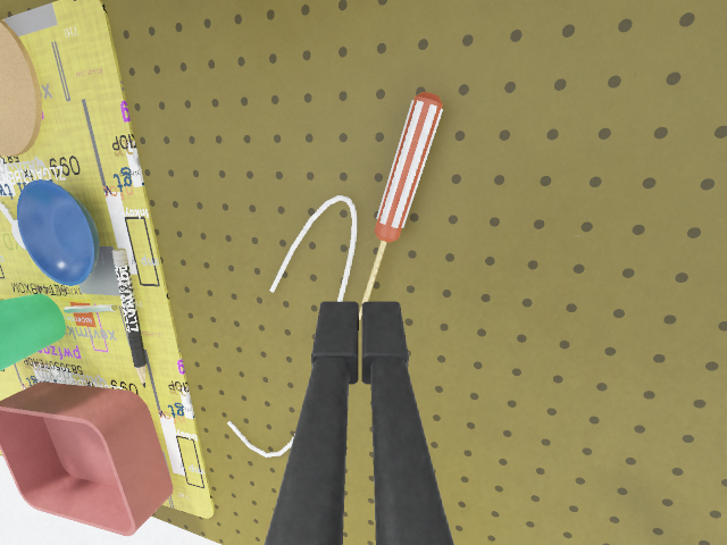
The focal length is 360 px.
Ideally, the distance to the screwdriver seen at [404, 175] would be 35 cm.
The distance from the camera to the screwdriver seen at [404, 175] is 18.6 cm.
